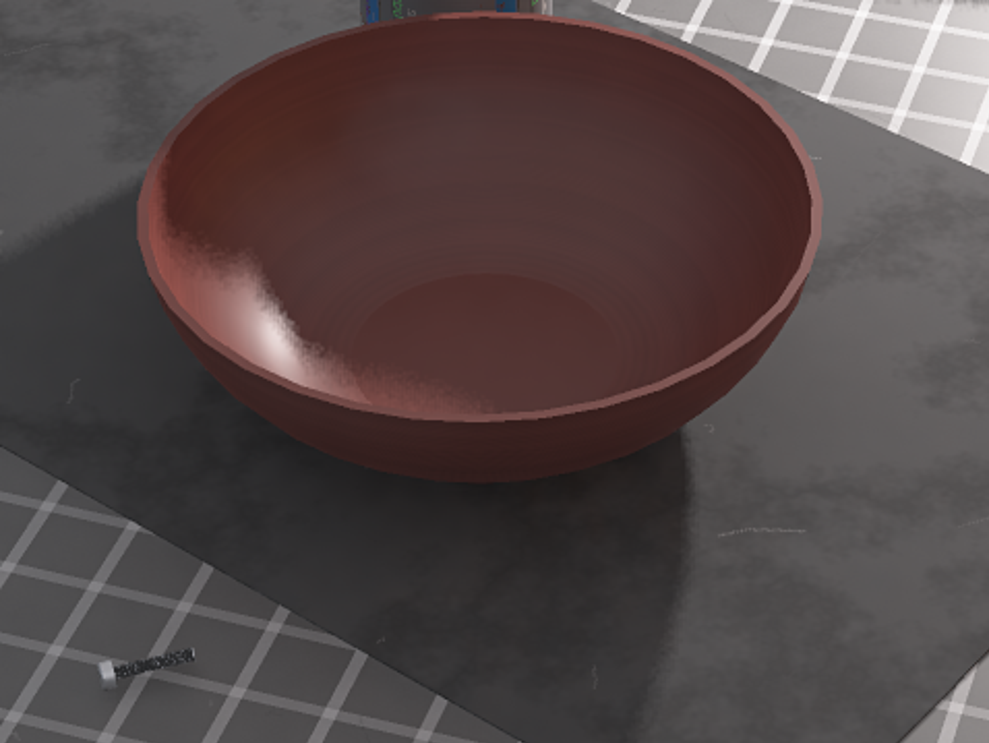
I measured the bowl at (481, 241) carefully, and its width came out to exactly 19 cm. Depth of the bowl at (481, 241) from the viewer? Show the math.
Actual size = 19.0 cm (given)
Endpoints: (140, 231), (809, 262)
Size in the image = √((809 − 140)² + (262 − 231)²) = 670 px
Focal length ≈ 3330 px
Depth = focal length × actual size / size in the image = 3330 × 19.0 / 670 = 94.4 cm
